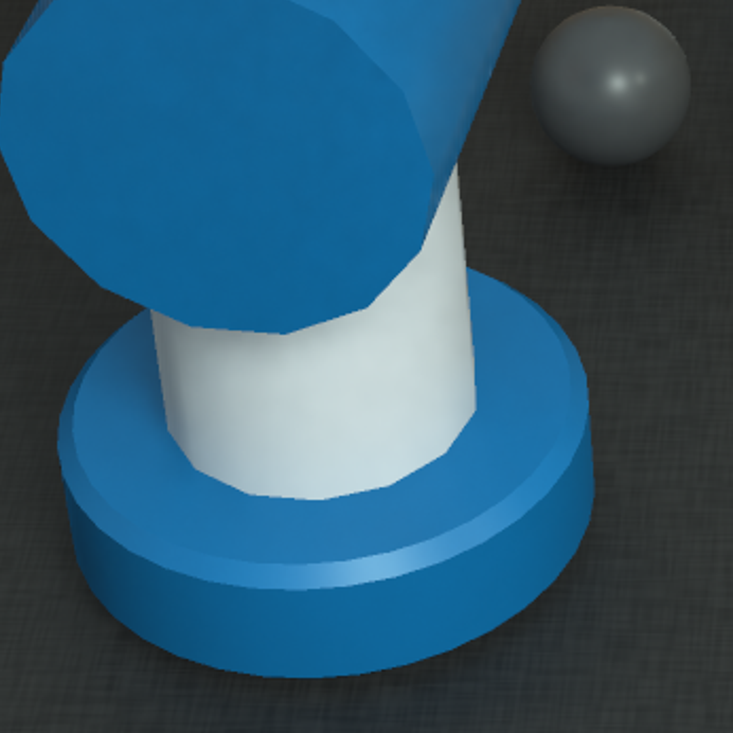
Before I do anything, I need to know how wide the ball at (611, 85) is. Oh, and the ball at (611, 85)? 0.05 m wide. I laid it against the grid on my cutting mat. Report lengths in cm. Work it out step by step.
Actual size ≈ 5.0 cm, as given
There's nothing to calculate: the width is 5.0 cm.
